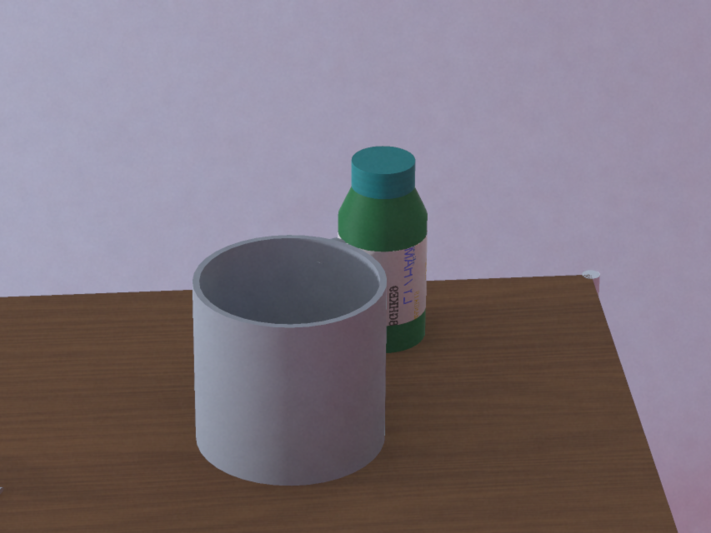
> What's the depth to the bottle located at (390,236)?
1.39 metres
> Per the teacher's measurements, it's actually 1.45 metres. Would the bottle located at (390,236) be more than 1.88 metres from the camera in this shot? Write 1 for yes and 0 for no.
0
